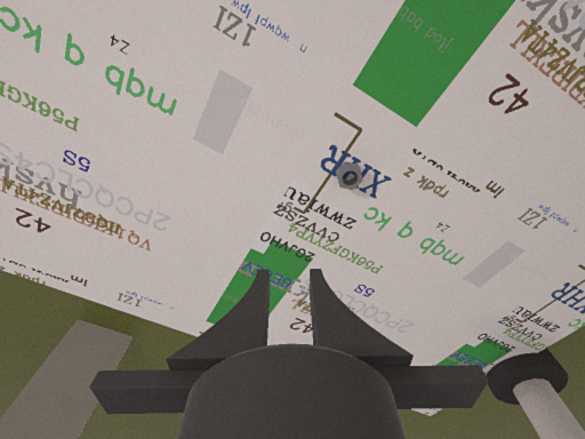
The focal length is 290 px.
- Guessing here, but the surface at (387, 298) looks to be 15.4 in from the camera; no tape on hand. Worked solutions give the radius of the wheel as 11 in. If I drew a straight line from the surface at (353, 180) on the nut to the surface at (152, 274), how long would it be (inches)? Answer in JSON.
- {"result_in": 9}
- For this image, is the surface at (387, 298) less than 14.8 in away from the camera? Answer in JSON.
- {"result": true}
